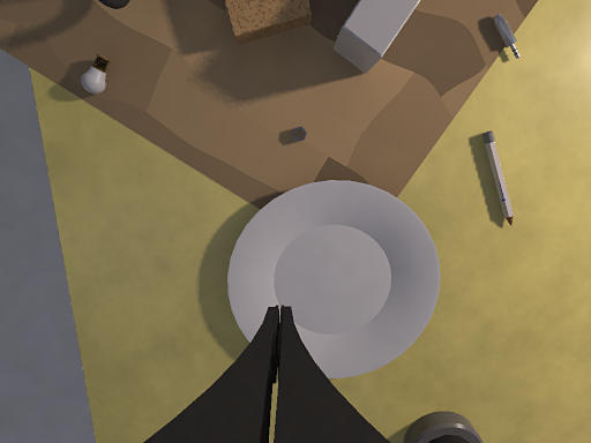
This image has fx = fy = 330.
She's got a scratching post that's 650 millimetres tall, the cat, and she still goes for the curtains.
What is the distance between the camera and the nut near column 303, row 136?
321 millimetres.
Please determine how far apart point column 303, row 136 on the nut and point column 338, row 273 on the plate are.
147 millimetres.
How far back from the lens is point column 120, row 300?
359 millimetres.
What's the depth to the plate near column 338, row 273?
350 millimetres.
